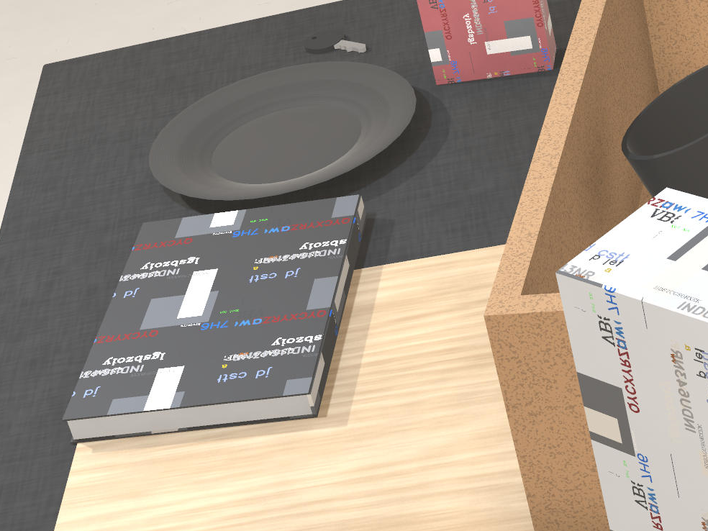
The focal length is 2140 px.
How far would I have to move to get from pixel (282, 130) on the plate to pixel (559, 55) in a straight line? About 18 centimeters.
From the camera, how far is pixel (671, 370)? About 67.7 centimeters.
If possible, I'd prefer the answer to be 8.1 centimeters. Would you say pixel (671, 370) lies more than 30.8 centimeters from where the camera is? Yes.
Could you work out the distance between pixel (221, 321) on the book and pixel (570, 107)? About 23.1 centimeters.
